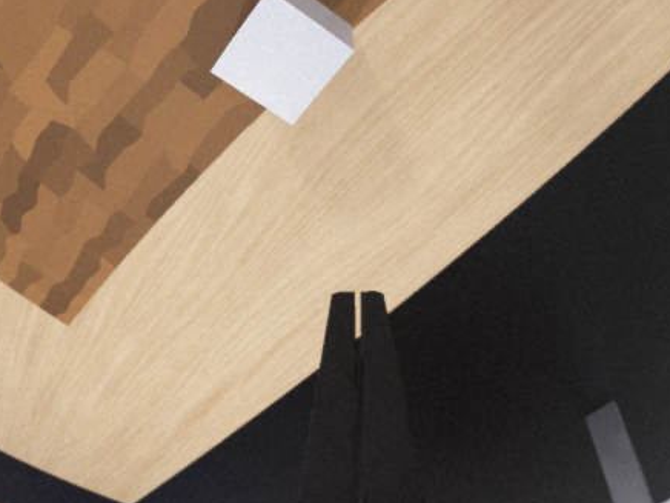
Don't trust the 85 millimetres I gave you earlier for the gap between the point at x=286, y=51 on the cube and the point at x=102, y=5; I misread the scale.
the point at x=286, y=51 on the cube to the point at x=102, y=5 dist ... 104 millimetres
